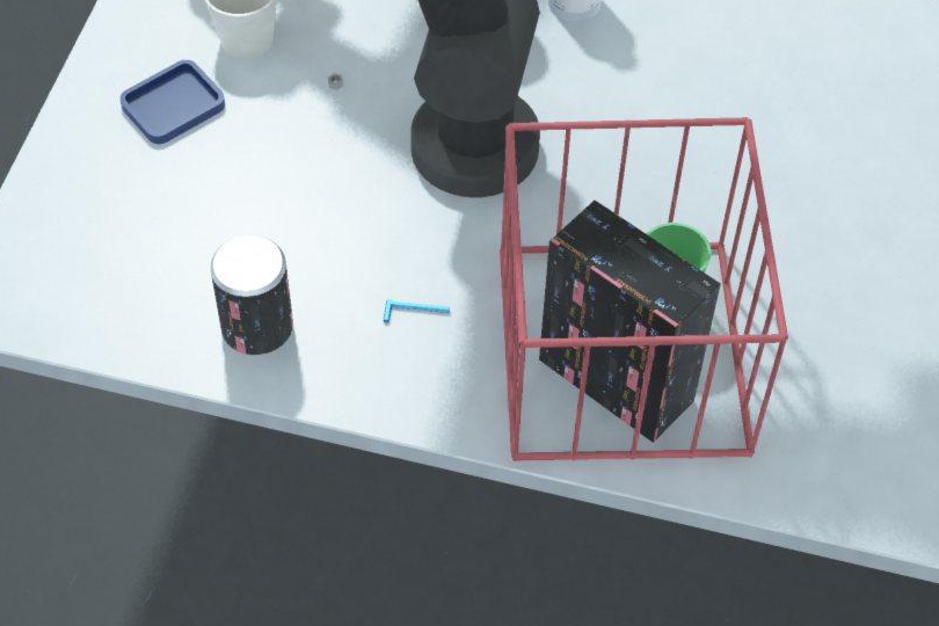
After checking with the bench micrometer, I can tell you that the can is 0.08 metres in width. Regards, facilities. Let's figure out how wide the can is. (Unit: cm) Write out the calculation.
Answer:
Actual span ≈ 8.0 cm (as stated)
Answer: 8.0 cm
